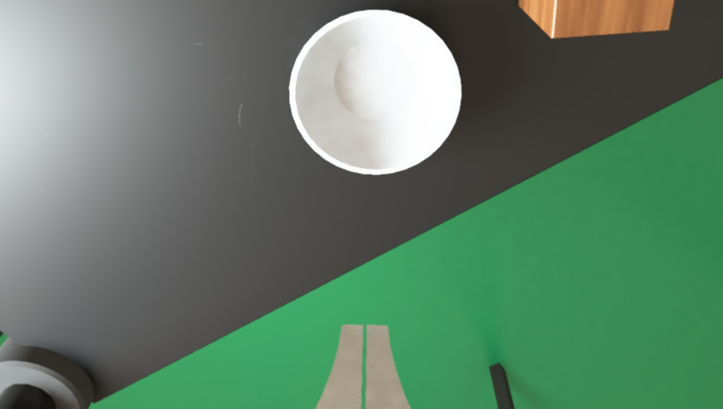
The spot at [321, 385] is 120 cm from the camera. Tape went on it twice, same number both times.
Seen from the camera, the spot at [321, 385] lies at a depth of 120 cm.
